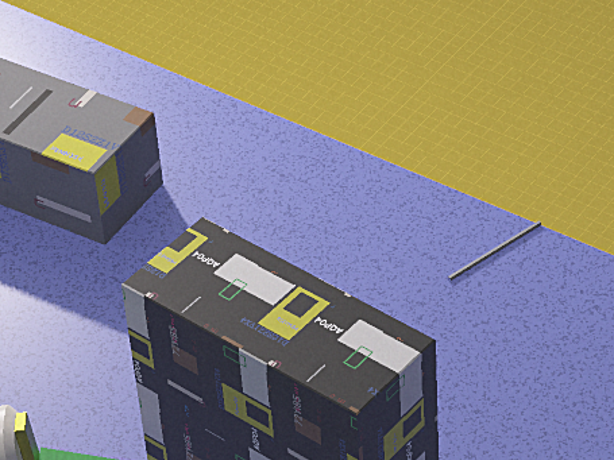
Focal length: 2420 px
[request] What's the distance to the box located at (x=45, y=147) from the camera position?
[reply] 1.6 m.
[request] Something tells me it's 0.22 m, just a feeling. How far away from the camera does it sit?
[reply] 1.6 m.
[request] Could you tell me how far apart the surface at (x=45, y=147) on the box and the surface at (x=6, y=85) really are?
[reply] 0.07 m.
